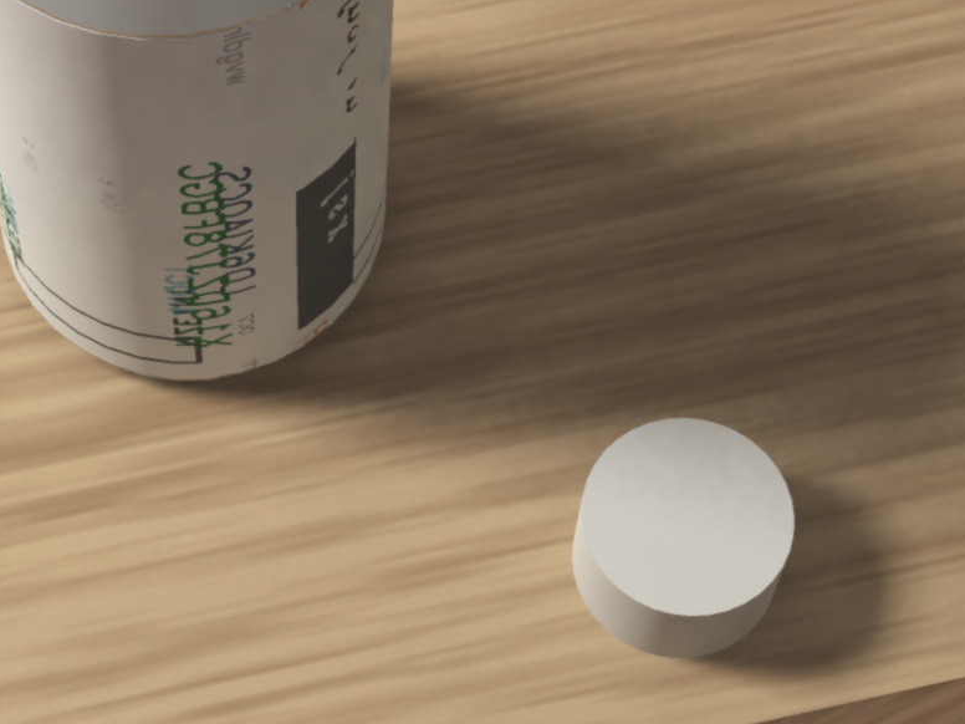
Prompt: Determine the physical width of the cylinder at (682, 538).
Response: Approx. 3.3 cm.

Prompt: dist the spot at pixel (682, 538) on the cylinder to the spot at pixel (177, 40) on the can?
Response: Approx. 12.8 cm.

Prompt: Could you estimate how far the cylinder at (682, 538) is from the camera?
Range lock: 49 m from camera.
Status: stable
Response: 49 m can't be right. It looks like about 49.2 cm.

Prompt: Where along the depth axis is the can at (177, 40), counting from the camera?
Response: Approx. 42.3 cm.

